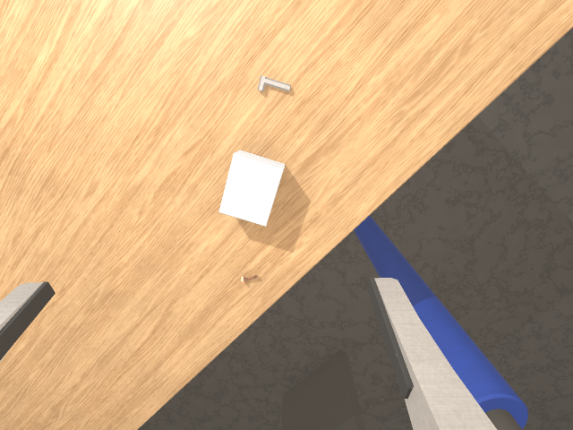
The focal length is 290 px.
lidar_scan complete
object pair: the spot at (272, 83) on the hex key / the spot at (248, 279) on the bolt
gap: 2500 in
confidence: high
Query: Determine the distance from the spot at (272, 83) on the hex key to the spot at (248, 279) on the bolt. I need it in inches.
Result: It looks closer to 9.3 in, so I'd double-check that 2500 in.
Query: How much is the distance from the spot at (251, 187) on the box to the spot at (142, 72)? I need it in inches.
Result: 6.8 in
